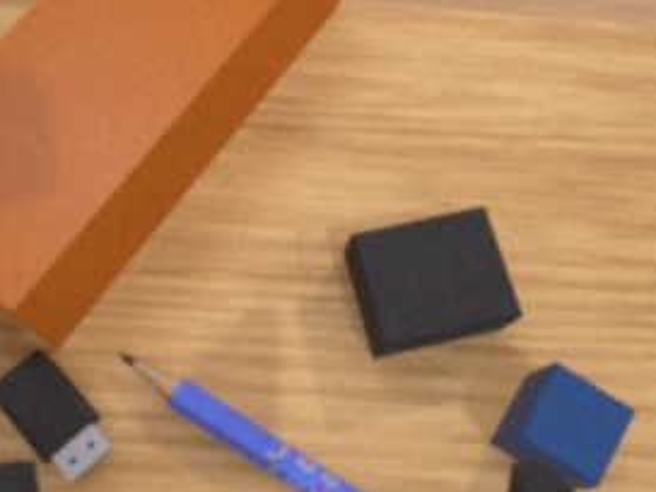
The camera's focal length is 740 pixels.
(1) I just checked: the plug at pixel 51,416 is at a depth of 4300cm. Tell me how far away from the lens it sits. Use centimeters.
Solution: 4300cm can't be right. It looks like about 19.3cm.
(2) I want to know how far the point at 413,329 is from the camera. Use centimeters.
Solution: The point at 413,329 sits about 20.3cm away.
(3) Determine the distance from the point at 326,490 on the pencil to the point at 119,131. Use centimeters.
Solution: About 10.8cm, straight-line.
